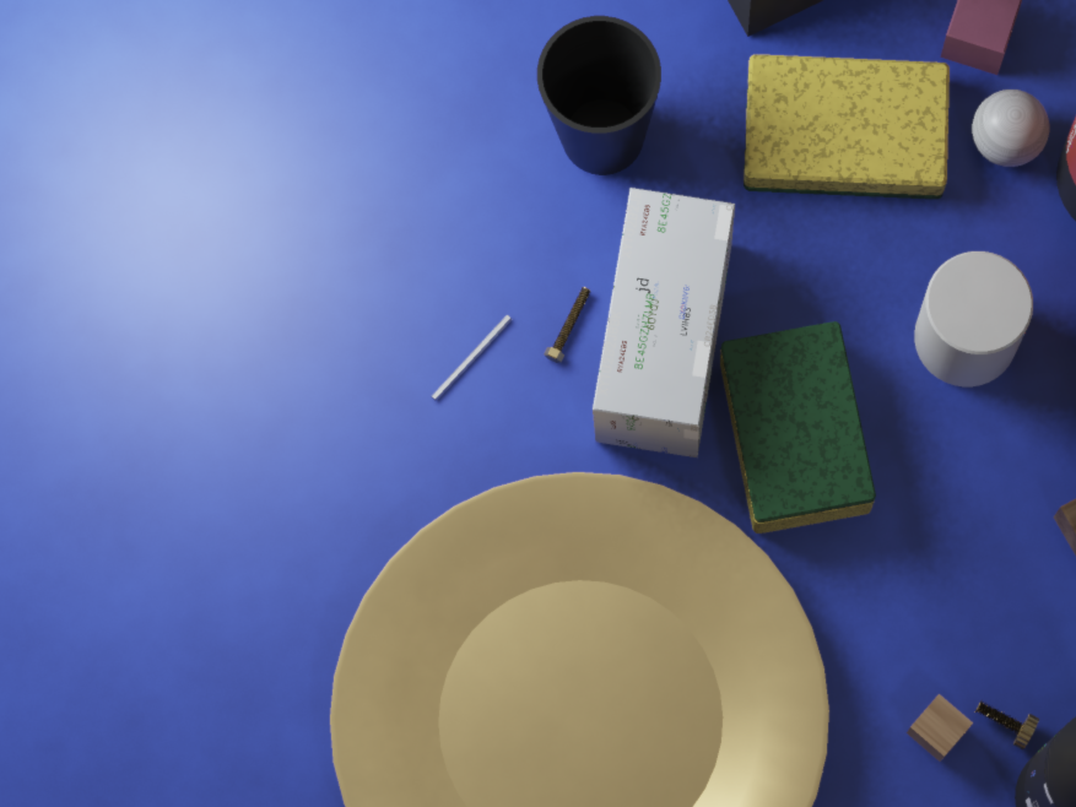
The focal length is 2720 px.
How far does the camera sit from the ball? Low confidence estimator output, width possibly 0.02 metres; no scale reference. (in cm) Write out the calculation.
Physical size ≈ 4.1 cm
Edges: (973, 128), (1048, 128)
Size in pixels = 1048 − 973 = 75 px
Depth = focal length × physical size ÷ size in pixels = 2720 × 4.1 ÷ 75 = 148.7 cm
